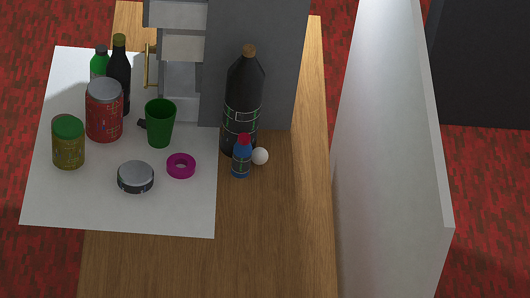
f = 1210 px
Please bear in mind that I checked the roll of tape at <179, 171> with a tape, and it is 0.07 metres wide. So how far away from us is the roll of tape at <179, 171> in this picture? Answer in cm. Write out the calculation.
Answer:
Real size ≈ 7.0 cm, as given
Edges: (166, 165), (195, 165)
Size in the image = 195 - 166 = 29 px
Depth = focal length * real size / size in the image = 1210 * 7.0 / 29 = 292.1 cm
